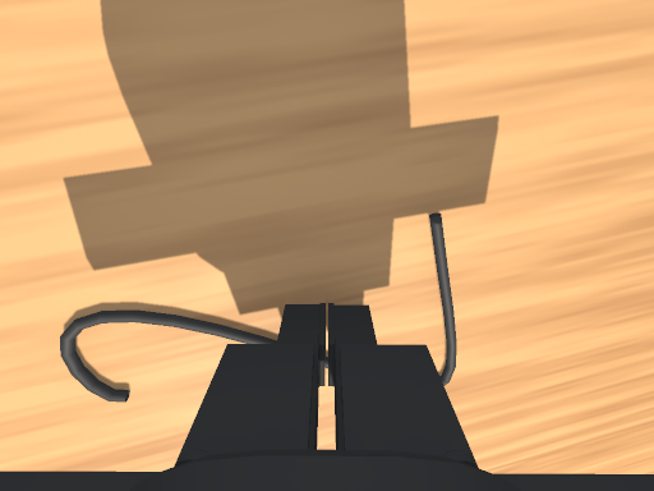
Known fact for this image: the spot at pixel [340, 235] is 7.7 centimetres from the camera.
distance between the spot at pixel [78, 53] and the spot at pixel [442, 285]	9.5 centimetres
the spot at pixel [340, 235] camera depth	7.7 centimetres
